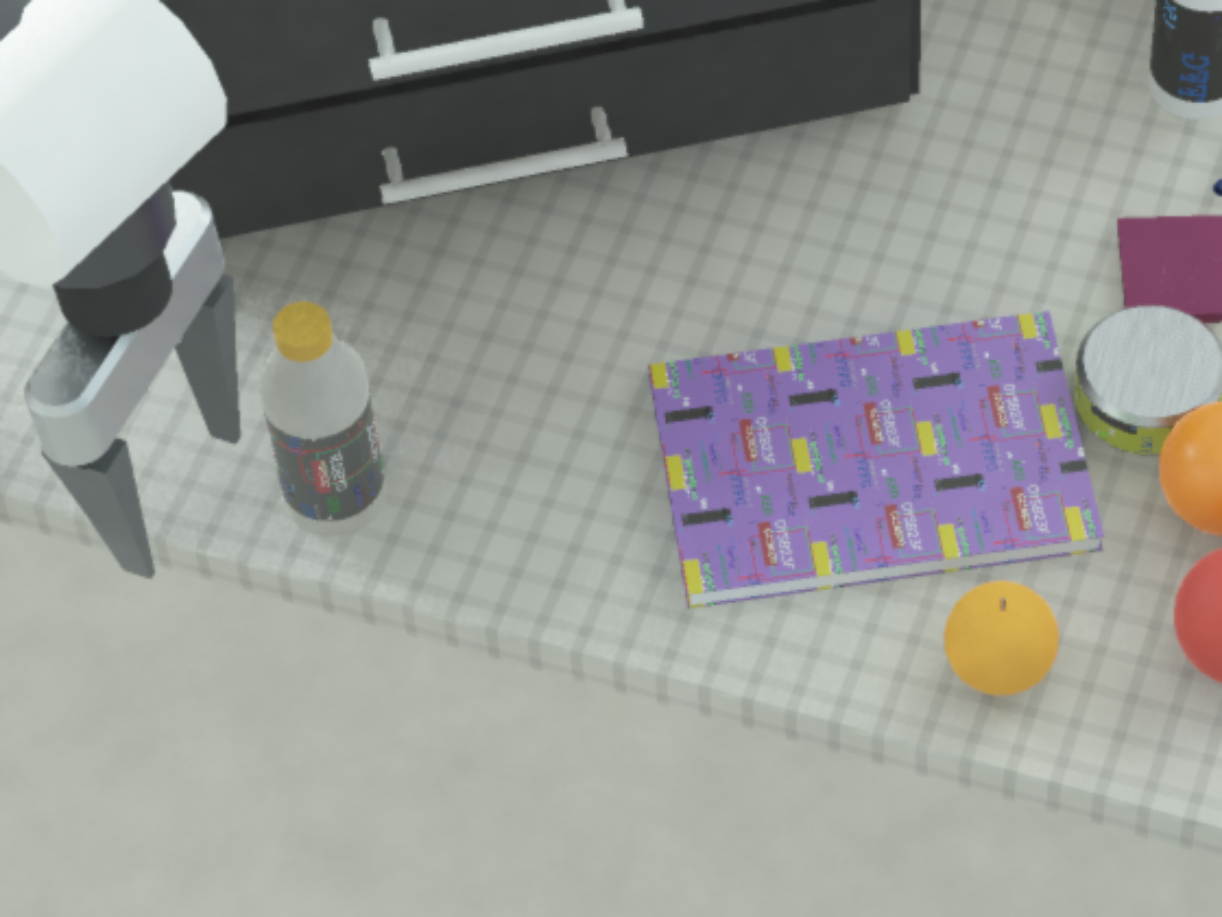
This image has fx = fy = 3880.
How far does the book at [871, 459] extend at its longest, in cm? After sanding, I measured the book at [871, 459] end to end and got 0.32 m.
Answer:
32 cm.
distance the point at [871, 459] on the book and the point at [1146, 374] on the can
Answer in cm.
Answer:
About 22 cm.
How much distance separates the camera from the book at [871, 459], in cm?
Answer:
About 300 cm.
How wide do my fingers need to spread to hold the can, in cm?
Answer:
About 12 cm.
